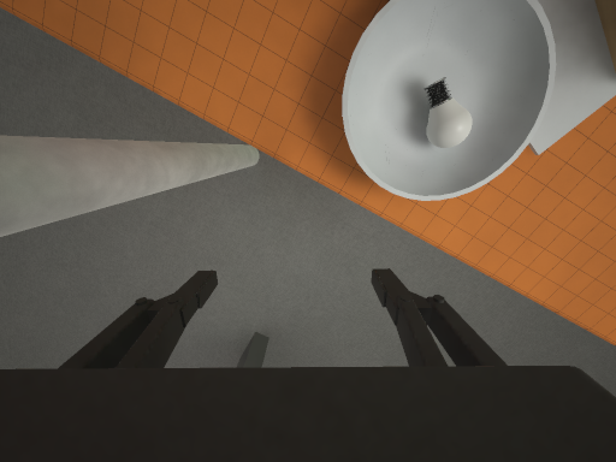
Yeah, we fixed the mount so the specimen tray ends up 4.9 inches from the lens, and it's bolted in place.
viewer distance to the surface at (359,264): 47.6 inches
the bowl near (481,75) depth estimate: 5.5 inches
